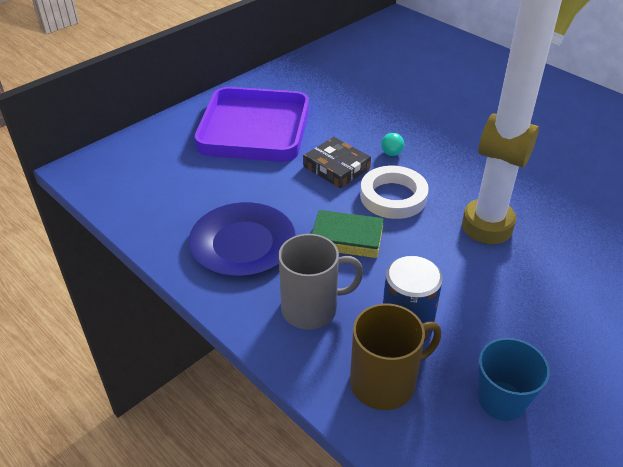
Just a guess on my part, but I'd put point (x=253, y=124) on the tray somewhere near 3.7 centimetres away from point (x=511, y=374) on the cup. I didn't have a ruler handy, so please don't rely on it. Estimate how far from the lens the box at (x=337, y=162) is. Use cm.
118.4 centimetres
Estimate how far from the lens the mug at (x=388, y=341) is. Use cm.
88.2 centimetres
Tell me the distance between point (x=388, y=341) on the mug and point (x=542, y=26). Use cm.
44.4 centimetres
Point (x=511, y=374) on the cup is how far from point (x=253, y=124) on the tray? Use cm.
71.1 centimetres
